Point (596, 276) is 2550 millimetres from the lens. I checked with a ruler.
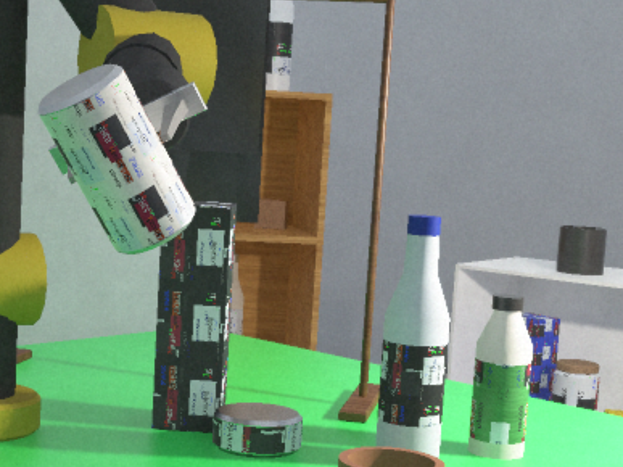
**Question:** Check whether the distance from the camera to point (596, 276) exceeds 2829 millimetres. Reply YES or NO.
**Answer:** NO

